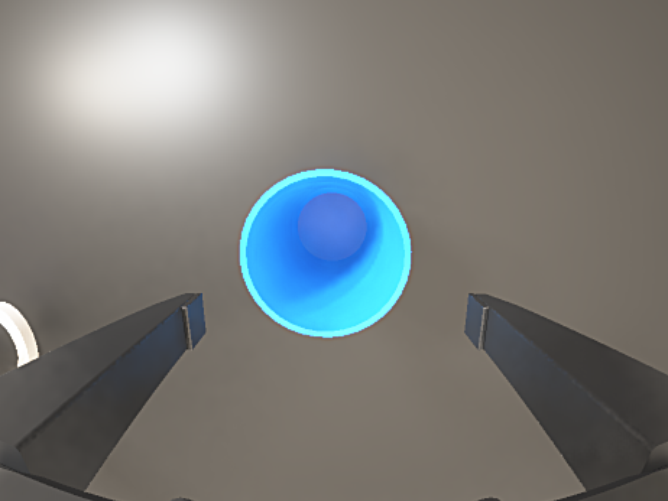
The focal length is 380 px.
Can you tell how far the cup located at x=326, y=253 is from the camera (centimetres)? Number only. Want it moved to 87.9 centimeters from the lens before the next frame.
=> 28.6
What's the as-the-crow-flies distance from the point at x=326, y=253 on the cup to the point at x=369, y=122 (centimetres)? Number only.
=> 10.4
